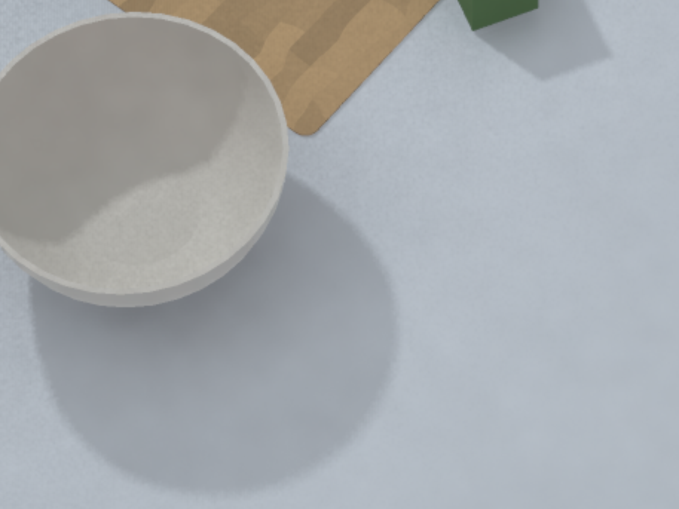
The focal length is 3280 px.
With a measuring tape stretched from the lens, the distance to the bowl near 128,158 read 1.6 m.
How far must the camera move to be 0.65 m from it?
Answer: 0.95 m
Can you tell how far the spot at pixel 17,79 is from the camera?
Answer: about 1.56 m
